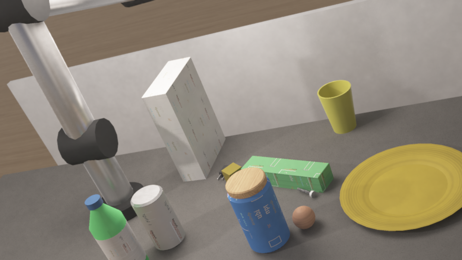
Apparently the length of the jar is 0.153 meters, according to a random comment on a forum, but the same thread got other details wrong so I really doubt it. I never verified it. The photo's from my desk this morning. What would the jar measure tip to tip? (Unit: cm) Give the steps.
Distance from the camera ≈ 110.3 cm
Edge pixels: (241, 169), (273, 251)
Size in pixels = √((273 - 241)² + (251 - 169)²) = 88 px
Focal length ≈ 620 px
True size = distance from the camera × size in pixels / focal length = 110.3 × 88 / 620 = 15.7 cm
